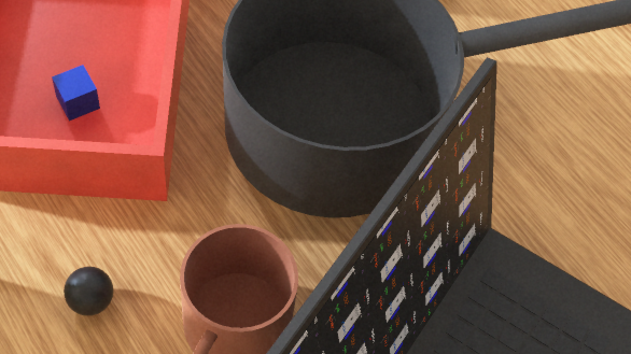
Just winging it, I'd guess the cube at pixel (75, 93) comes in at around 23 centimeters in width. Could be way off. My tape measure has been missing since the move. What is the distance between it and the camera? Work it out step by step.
True span ~ 3.3 cm
Edges: (59, 99), (93, 85)
Span in the image = sqrt((93 - 59)**2 + (99 - 85)**2) = 37 px
Focal length ~ 1020 px
Distance from the camera = focal length * true span / span in the image = 1020 * 3.3 / 37 = 91.0 cm
